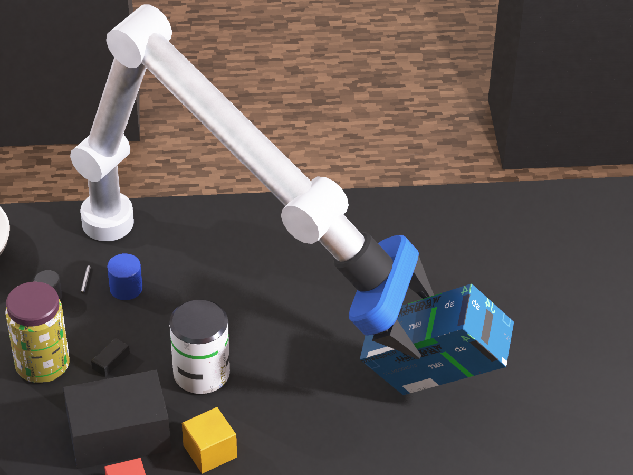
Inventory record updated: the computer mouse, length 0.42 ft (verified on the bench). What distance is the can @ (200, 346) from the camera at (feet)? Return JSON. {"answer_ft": 7.2}
